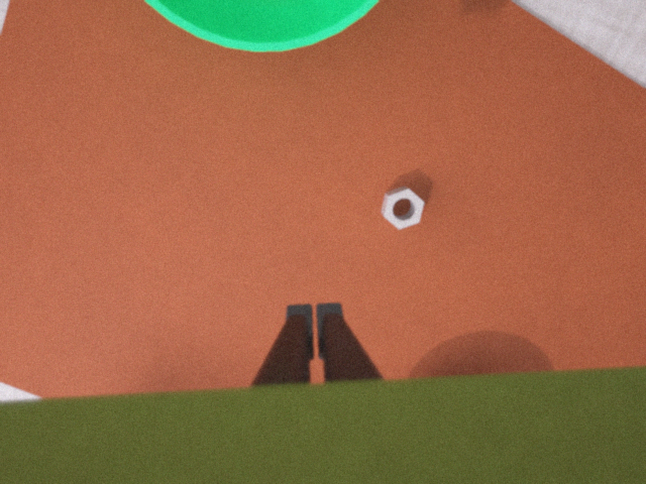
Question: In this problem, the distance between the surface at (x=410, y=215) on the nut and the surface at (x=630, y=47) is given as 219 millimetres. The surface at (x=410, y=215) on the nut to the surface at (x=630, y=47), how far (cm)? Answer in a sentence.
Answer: The answer is 21.9 cm.

